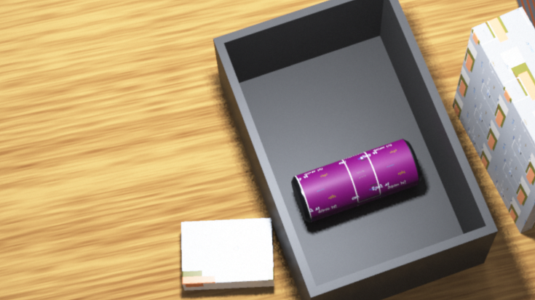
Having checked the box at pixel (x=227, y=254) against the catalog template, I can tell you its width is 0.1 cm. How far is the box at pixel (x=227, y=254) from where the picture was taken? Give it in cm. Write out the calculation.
0.1 cm can't be right, so I'll go by the picture.
Real span ≈ 9.7 cm
Edges: (182, 256), (272, 252)
Span in pixels = √((272 − 182)² + (256 − 252)²) = 90 px
Focal length ≈ 1390 px
Depth = focal length × real span ÷ span in pixels = 1390 × 9.7 ÷ 90 = 149.8 cm
